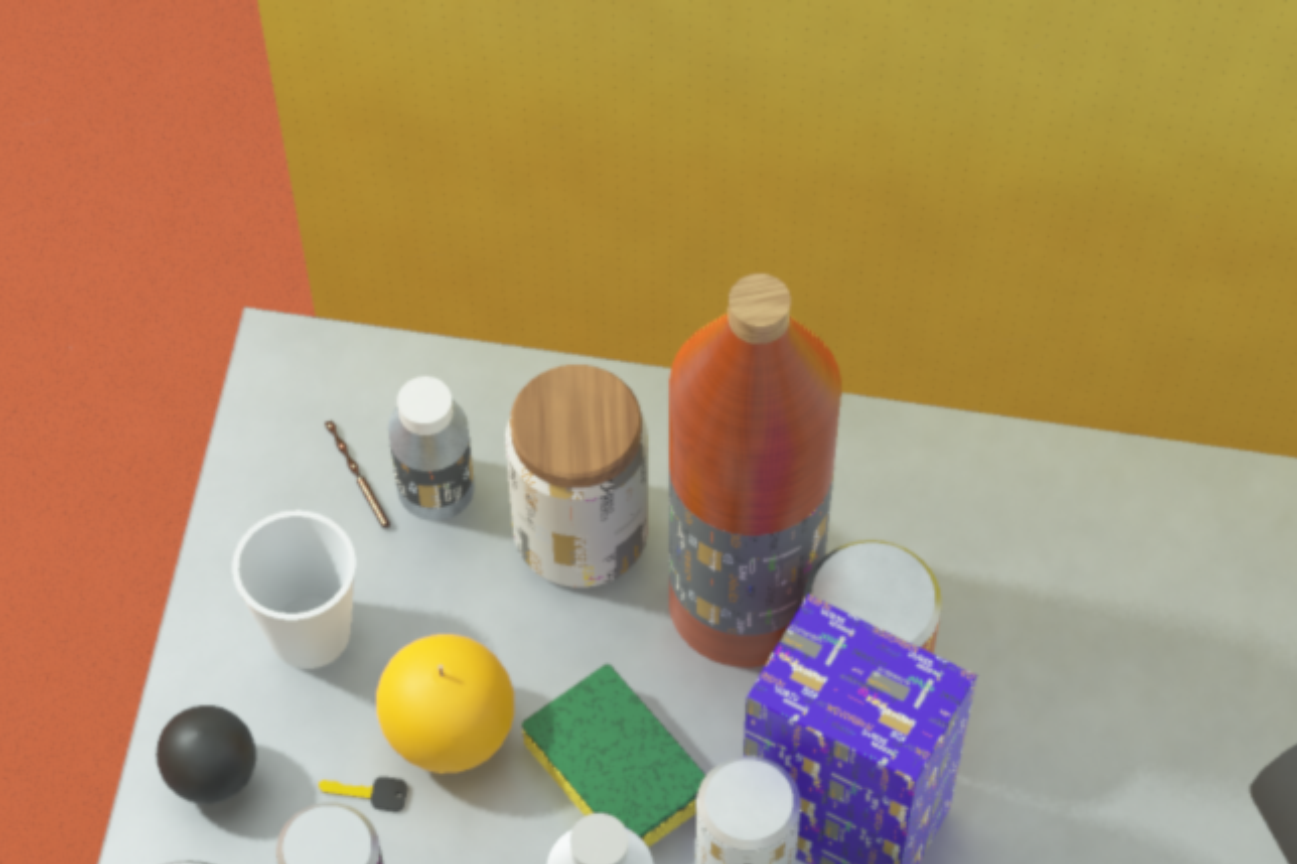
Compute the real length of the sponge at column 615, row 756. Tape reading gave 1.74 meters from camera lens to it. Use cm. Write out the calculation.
Distance = 174.0 cm (as stated)
Edges: (560, 697), (673, 828)
Apparent size = sqrt((673 - 560)**2 + (828 - 697)**2) = 173 px
Focal length ~ 3150 px
Physical size = distance * apparent size / focal length = 174.0 * 173 / 3150 = 9.6 cm
